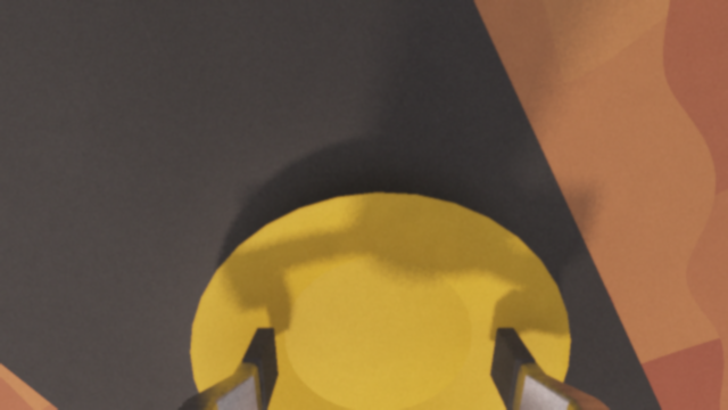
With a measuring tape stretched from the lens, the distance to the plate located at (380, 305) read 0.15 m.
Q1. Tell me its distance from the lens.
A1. 0.15 m.

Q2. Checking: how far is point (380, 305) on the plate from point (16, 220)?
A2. 0.166 m.

